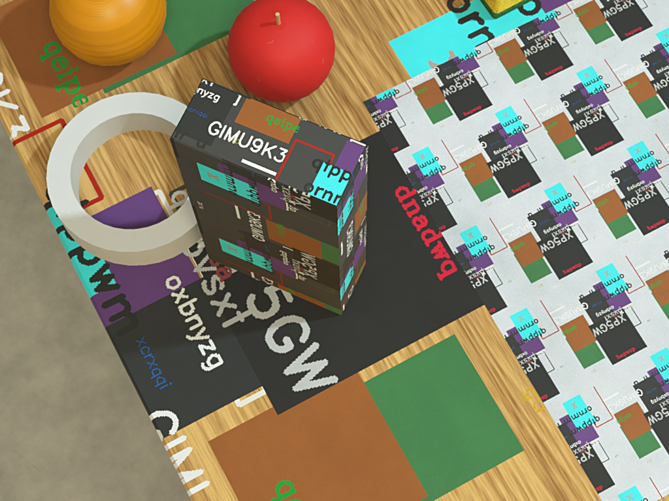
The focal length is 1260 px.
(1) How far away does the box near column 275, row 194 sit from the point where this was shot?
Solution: ~60.2 centimetres
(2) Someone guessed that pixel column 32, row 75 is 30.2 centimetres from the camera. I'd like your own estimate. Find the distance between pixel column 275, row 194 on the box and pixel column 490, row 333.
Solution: ~19.7 centimetres
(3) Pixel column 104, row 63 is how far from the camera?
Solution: ~77.5 centimetres
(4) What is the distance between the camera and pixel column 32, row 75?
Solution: ~80.2 centimetres
